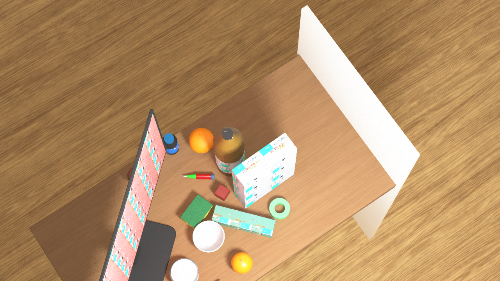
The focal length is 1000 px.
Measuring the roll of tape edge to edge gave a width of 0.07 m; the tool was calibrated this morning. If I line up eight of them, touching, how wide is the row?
That comes to 0.56 m.
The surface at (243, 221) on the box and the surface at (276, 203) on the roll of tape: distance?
From the surface at (243, 221) on the box to the surface at (276, 203) on the roll of tape it is 0.13 m.
